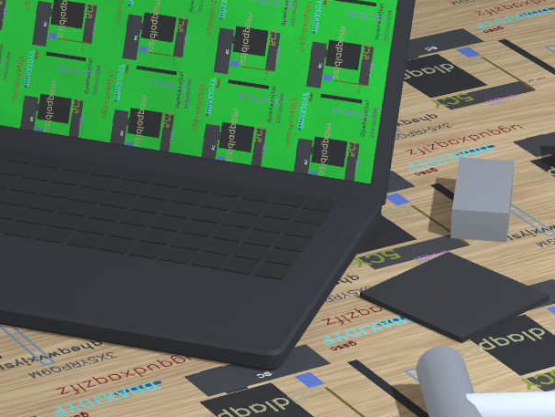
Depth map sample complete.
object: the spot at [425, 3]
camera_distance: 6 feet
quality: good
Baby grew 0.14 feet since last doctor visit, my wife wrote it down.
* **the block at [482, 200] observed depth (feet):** 5
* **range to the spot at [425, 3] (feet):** 6
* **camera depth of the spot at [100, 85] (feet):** 5
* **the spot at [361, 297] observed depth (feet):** 5
